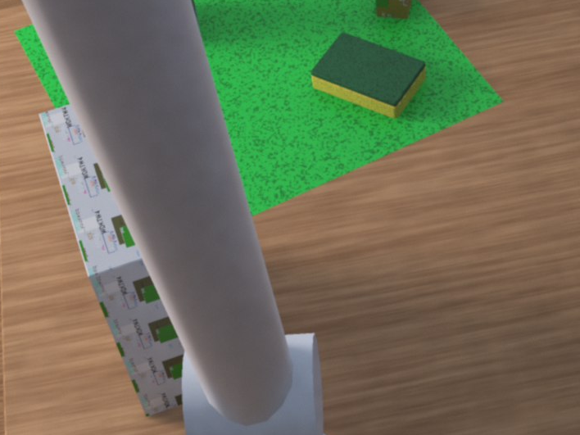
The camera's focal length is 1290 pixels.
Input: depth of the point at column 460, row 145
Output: 124.9 centimetres
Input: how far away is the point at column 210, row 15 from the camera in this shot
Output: 139.7 centimetres
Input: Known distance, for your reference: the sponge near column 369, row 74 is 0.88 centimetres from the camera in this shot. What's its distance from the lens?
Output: Roughly 128.5 centimetres. The 0.88 centimetres figure must have the wrong number or unit.
